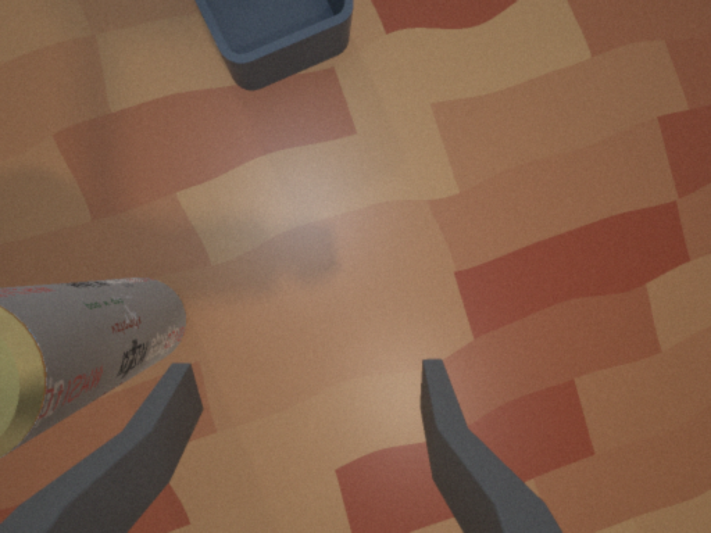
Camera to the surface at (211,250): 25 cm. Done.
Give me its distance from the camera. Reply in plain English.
That's 25 cm.
